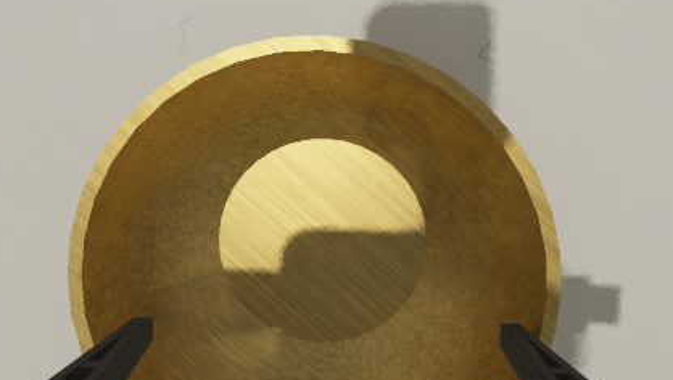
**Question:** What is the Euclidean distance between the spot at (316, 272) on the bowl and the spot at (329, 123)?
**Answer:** 4.1 cm or so.

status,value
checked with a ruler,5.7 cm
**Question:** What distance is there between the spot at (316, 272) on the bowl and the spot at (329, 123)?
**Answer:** I get 5.7 cm.

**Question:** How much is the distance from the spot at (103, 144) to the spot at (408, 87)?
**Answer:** I get 11.9 cm.

